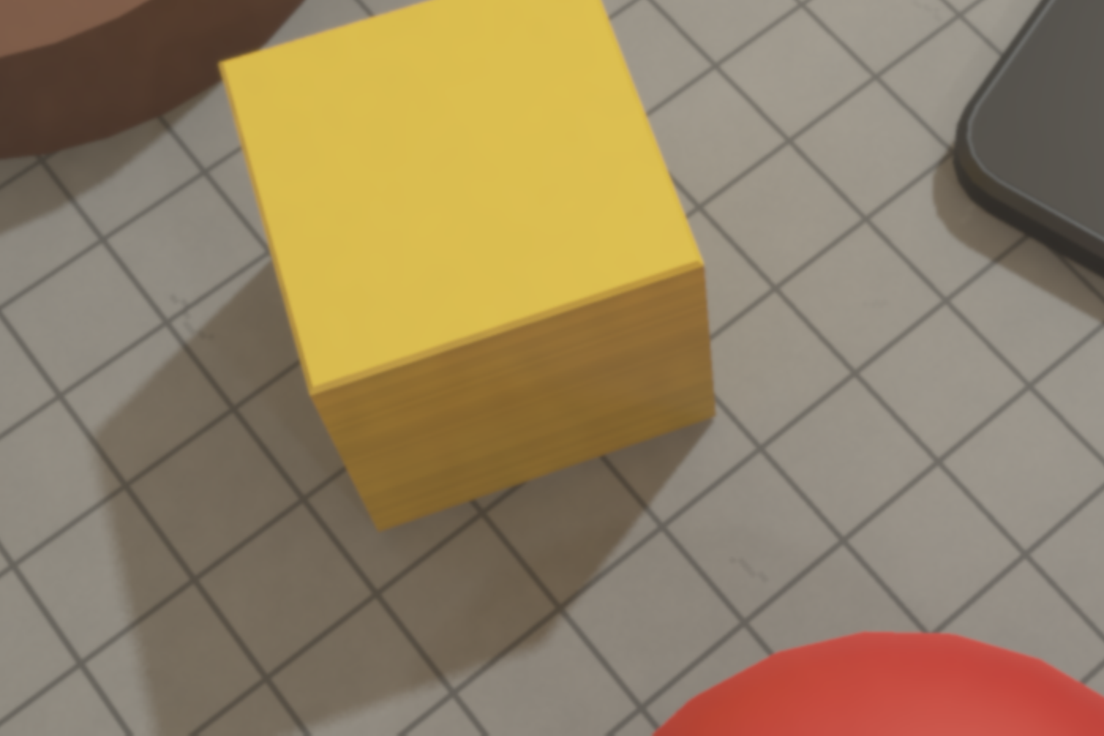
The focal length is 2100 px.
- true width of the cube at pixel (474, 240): 4.3 cm
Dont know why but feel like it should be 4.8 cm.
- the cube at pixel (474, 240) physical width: 4.3 cm
